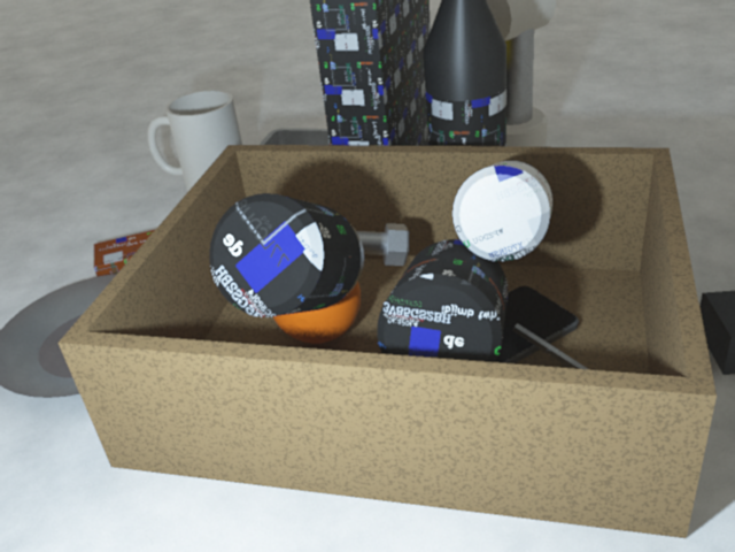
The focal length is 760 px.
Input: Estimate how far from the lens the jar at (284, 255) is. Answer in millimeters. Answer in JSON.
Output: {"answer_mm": 497}
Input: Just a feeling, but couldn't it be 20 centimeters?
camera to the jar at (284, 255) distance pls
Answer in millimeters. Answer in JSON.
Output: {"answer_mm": 497}
